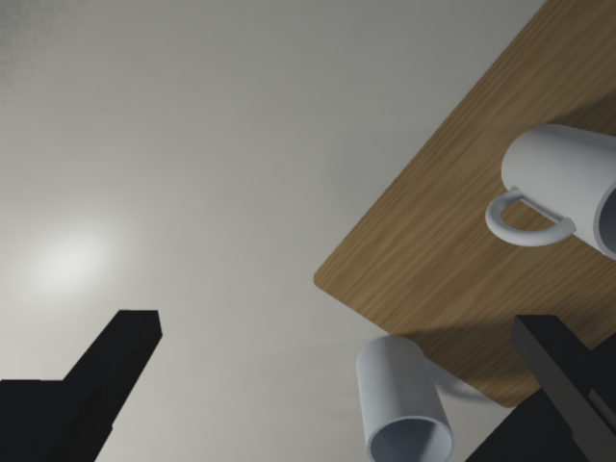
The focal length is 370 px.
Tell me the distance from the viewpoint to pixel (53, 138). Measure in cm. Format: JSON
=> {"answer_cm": 31.5}
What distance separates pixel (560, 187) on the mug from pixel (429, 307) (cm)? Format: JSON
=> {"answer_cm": 17.3}
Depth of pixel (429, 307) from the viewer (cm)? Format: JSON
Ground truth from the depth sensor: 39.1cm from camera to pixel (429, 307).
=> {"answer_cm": 39.1}
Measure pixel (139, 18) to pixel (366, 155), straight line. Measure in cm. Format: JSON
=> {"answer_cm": 21.4}
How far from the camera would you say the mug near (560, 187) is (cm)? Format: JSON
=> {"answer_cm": 25}
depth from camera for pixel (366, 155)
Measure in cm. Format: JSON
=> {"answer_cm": 33.2}
